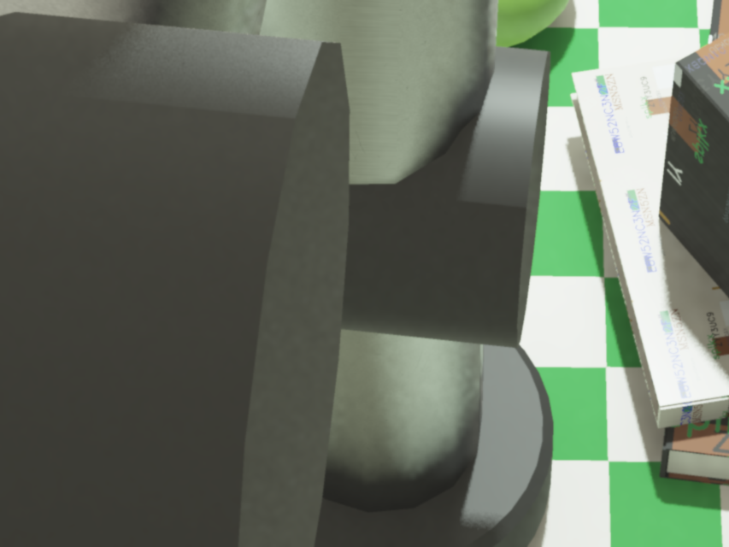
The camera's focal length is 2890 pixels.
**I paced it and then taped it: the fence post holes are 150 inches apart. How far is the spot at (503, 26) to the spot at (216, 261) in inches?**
30.9

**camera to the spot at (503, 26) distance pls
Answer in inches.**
43.3

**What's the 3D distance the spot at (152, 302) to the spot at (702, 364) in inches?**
27.8

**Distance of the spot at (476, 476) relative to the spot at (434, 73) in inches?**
8.6

